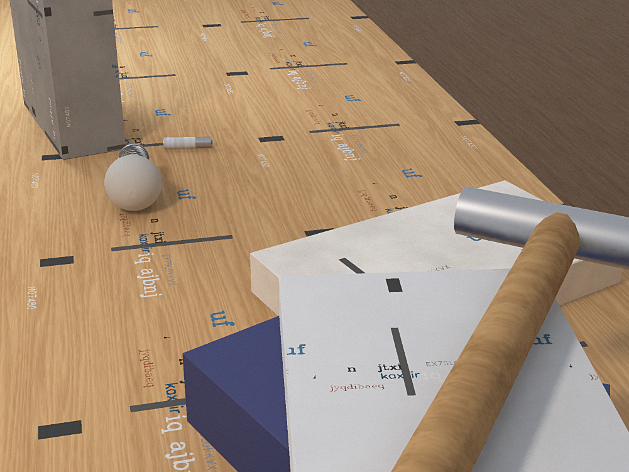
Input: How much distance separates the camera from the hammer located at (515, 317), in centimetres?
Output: 42 cm.
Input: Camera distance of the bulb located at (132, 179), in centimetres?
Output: 78.6 cm.
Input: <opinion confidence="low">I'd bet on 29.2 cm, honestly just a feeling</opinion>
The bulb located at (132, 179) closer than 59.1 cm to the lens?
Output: No.
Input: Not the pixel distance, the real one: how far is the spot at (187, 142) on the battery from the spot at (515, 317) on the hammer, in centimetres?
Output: 55.8 cm.
